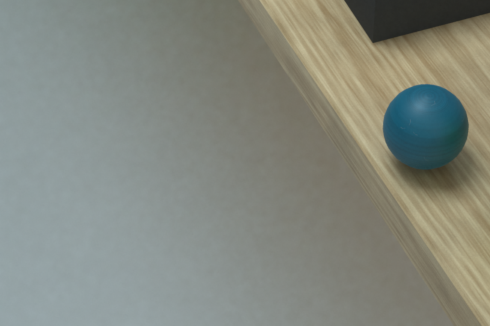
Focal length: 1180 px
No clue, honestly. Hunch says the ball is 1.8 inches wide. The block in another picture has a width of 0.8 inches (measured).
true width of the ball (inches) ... 1.6
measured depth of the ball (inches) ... 22.3
